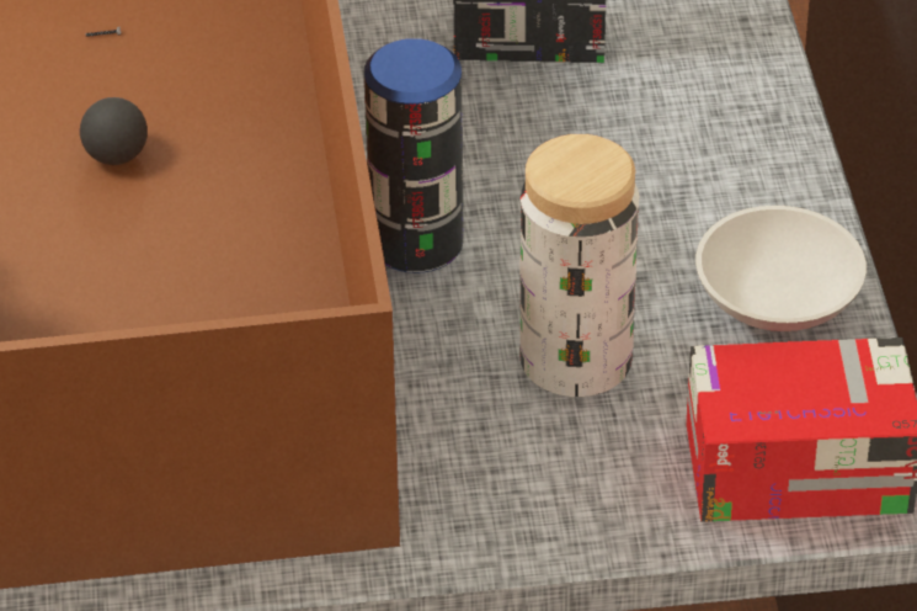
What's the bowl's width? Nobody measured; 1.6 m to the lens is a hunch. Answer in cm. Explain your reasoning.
Distance from the camera ≈ 167.2 cm
Endpoints: (697, 268), (864, 268)
Apparent size = 864 − 697 = 167 px
Focal length ≈ 3040 px
Physical size = distance from the camera × apparent size ÷ focal length = 167.2 × 167 ÷ 3040 = 9.2 cm
